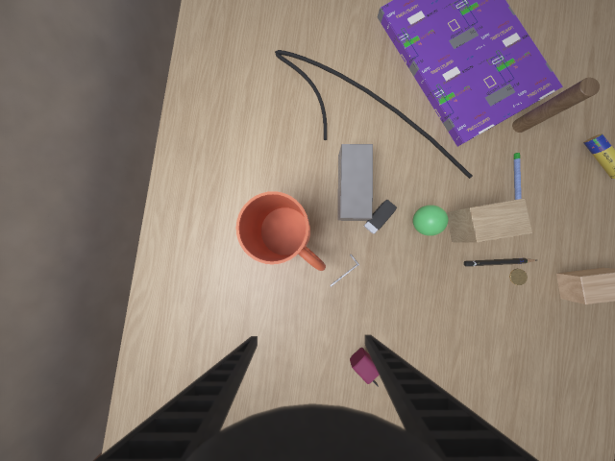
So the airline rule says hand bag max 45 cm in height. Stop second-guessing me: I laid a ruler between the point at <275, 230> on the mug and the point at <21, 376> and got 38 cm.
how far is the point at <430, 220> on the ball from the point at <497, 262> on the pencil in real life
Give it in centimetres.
12.7 cm.
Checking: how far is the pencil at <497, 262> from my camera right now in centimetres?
31.2 cm.
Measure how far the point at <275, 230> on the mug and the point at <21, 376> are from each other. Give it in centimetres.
38 cm.
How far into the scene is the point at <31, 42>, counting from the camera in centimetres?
25.3 cm.
